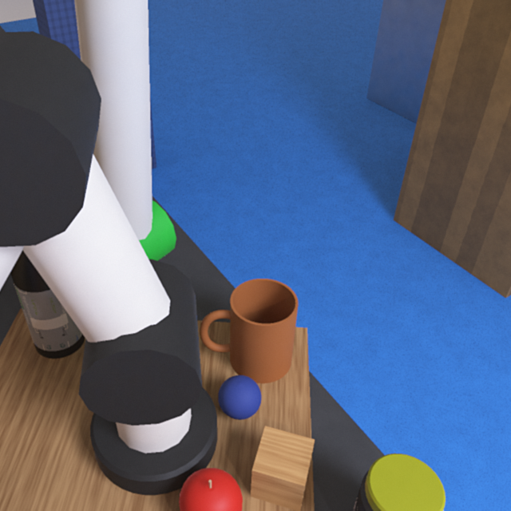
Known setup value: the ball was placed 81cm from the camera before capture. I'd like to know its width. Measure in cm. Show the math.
Distance = 81.0 cm (as stated)
Endpoints: (218, 397), (260, 397)
Apparent size = 260 - 218 = 42 px
Focal length ≈ 540 px
Real size = distance × apparent size / focal length = 81.0 × 42 / 540 = 6.3 cm
